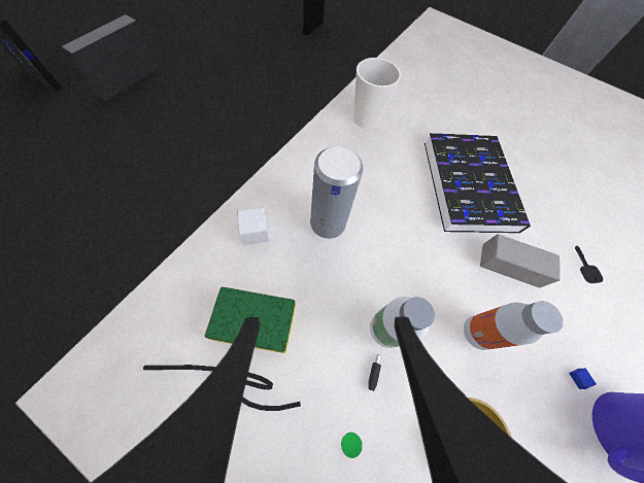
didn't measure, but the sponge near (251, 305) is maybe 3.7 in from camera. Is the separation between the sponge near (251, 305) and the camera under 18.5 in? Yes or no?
yes

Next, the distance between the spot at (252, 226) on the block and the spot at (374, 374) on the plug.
roughly 9.3 in

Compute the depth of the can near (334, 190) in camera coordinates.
roughly 11.8 in

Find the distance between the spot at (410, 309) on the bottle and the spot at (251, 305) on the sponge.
roughly 7.1 in

